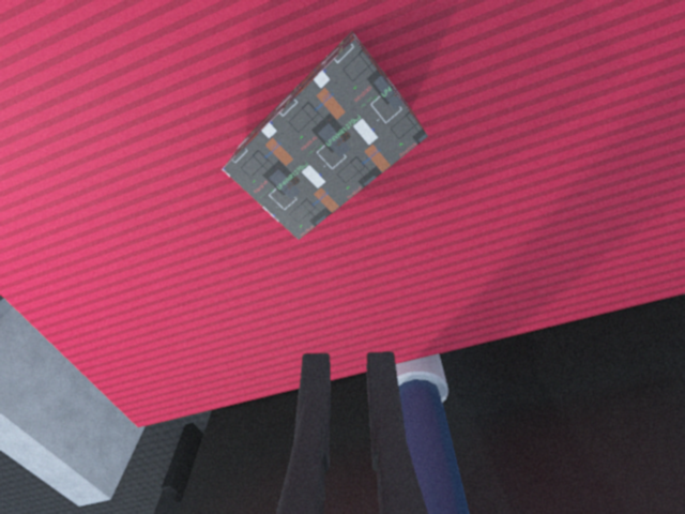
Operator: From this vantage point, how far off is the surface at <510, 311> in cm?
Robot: 51.3
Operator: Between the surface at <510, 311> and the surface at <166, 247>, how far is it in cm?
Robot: 42.7
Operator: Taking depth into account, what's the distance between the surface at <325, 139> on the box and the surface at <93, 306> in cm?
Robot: 39.9
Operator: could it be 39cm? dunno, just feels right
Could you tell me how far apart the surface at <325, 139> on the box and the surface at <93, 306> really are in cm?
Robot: 39.9
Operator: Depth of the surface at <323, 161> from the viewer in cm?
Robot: 31.5
